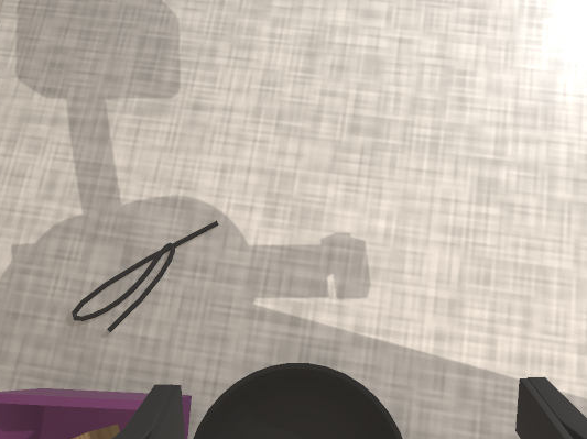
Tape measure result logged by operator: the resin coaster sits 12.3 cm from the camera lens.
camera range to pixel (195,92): 40.1 cm.
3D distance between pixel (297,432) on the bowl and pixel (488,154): 21.8 cm.
